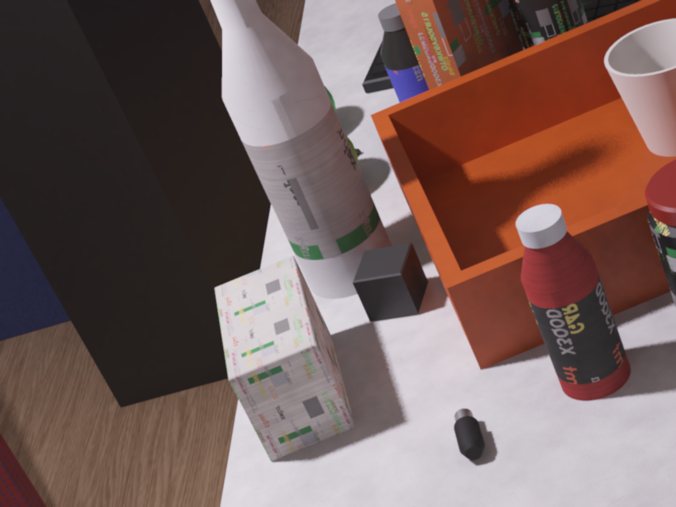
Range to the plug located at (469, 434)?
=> 1024 millimetres
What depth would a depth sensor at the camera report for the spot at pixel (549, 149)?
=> 1316 millimetres
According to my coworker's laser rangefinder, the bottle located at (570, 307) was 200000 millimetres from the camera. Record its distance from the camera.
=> 200000 millimetres can't be right. It looks like about 993 millimetres.
